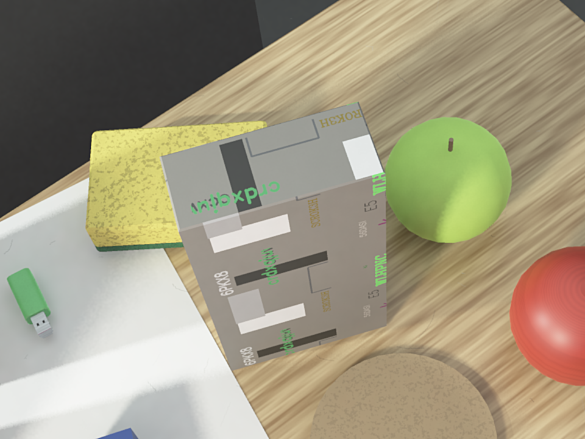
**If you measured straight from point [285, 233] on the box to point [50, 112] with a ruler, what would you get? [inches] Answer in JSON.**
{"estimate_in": 29.3}

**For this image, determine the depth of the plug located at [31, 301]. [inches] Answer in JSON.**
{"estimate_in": 23.7}

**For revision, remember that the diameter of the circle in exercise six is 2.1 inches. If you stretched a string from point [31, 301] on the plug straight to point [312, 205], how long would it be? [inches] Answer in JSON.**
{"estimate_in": 8.8}

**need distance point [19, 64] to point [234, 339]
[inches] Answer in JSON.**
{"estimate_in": 24.2}

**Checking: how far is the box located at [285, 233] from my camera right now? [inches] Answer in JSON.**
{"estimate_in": 18.3}

